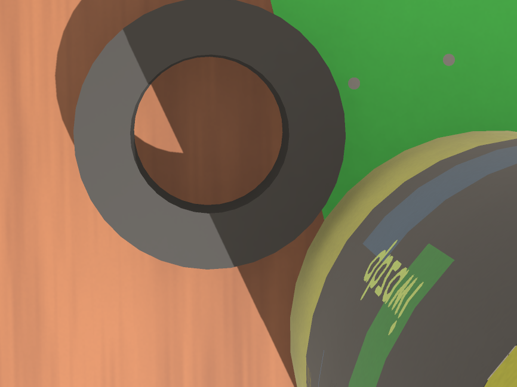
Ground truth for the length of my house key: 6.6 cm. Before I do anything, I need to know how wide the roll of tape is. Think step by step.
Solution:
Depth ≈ 26.3 cm
Edge pixels: (113, 229), (305, 37)
Span in the image = √((305 - 113)² + (229 - 37)²) = 272 px
Focal length ≈ 1310 px
True span = depth × span in the image / focal length = 26.3 × 272 / 1310 = 5.5 cm
